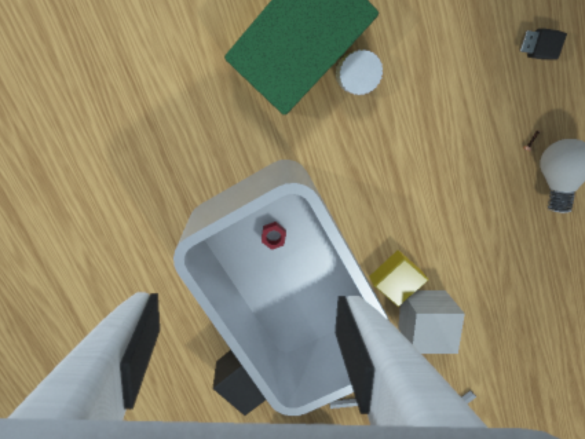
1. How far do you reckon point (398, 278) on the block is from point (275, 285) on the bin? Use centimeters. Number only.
10.3
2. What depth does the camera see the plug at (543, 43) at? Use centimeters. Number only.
33.8
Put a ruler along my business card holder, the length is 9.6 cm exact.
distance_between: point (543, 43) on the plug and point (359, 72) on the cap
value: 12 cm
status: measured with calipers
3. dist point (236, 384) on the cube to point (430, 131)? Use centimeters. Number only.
24.1
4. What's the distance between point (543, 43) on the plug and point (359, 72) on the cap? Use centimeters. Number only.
12
